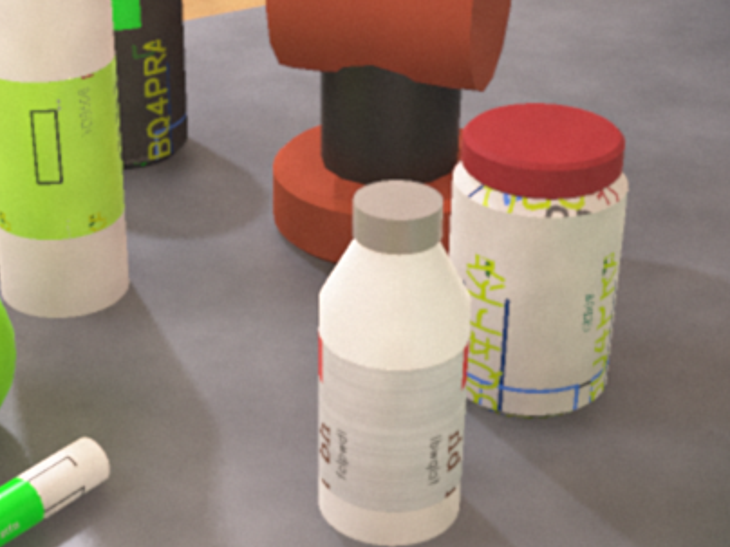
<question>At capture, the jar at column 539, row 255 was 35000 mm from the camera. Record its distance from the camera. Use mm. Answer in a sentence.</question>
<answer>That 35000 mm doesn't fit this picture. I'd estimate 581 mm.</answer>
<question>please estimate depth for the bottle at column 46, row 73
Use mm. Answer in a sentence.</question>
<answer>It's roughly 630 mm from the lens.</answer>
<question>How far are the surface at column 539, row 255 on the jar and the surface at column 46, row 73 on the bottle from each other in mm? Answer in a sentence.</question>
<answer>It's about 219 mm.</answer>
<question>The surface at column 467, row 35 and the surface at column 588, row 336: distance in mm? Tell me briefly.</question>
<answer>approx 151 mm</answer>
